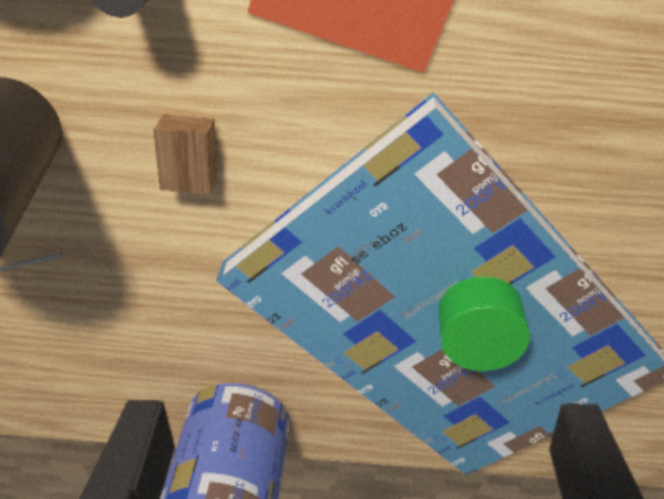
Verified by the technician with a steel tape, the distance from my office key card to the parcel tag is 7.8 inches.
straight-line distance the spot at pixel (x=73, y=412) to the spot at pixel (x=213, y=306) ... 6 inches
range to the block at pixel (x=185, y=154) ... 14 inches
